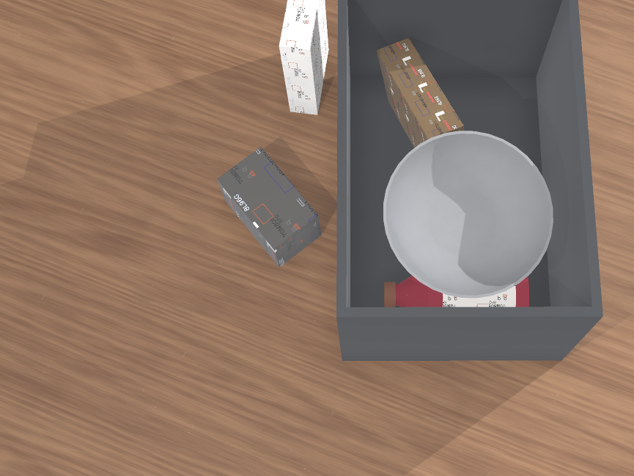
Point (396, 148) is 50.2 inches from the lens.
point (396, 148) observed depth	50.2 inches
